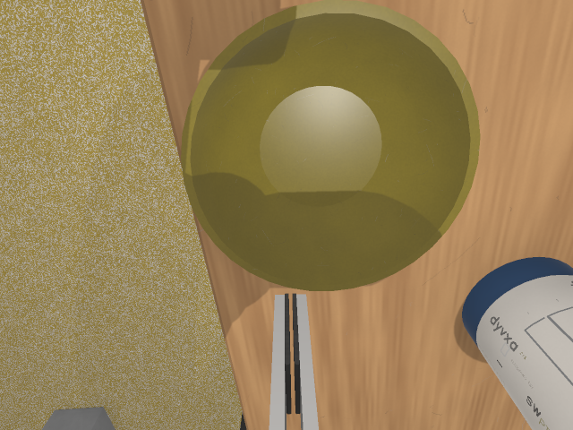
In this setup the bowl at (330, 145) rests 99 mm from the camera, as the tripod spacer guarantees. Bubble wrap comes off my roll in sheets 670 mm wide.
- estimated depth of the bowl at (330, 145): 99 mm.
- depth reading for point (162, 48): 91 mm.
